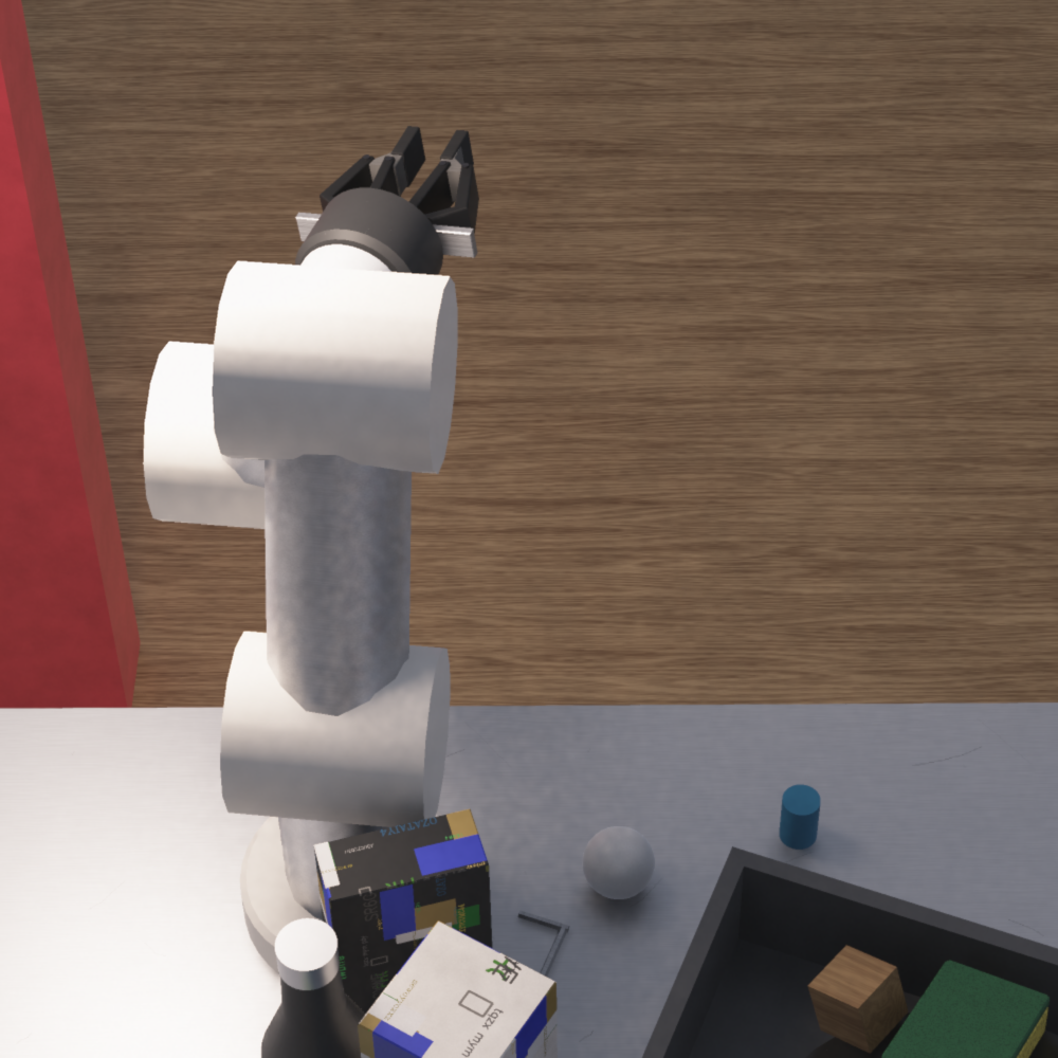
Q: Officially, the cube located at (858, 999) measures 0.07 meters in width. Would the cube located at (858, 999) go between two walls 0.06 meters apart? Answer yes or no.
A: No.
